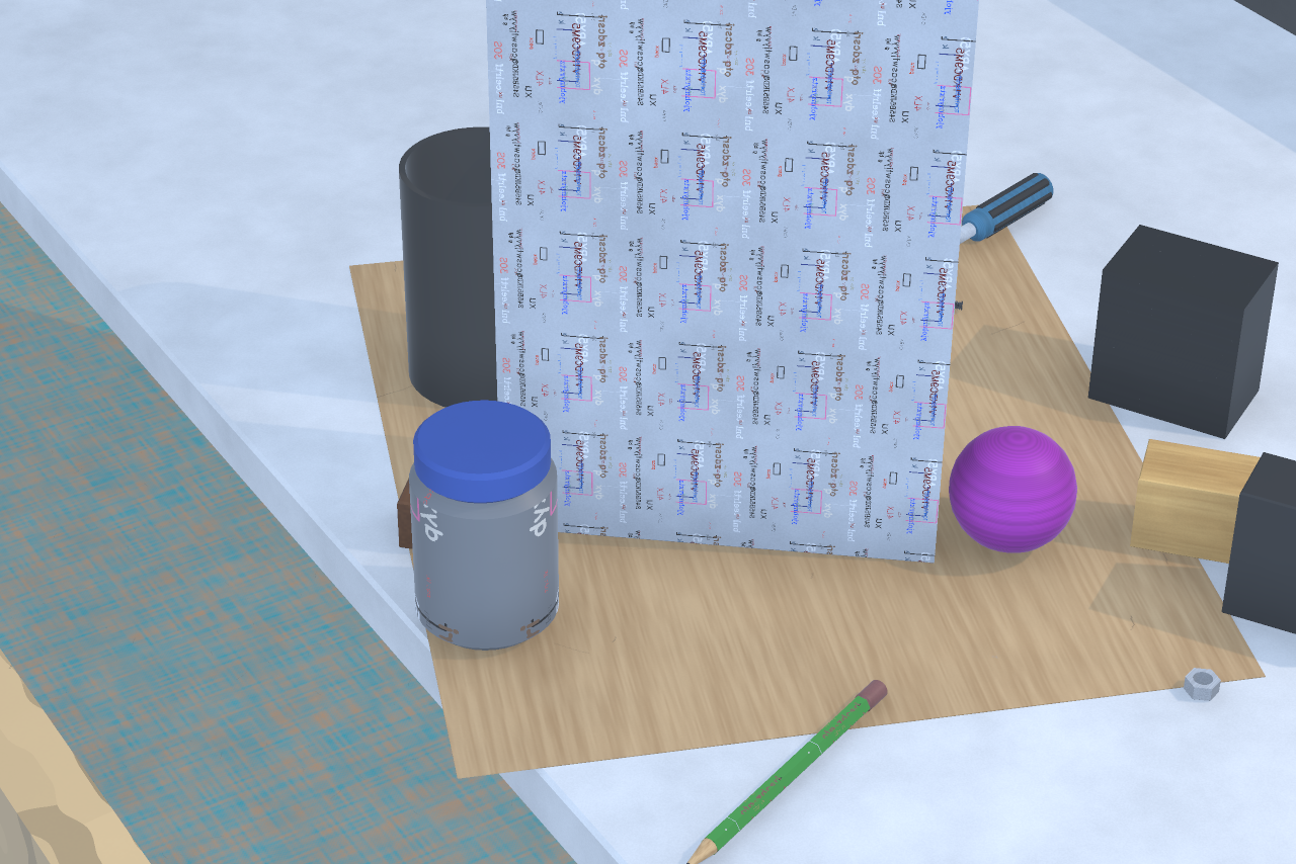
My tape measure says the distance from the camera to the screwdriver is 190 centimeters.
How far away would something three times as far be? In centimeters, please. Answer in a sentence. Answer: That comes to 570 centimeters.
